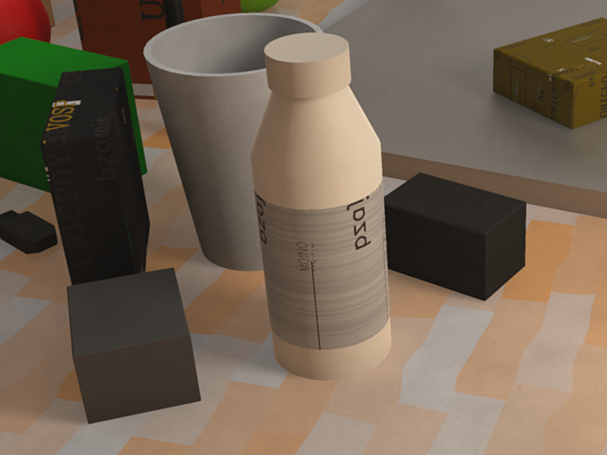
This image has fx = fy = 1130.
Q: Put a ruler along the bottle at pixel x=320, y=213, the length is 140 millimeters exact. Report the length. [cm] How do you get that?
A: Actual span = 14.0 cm (given)
No estimate is needed, so the answer is 14.0 cm.
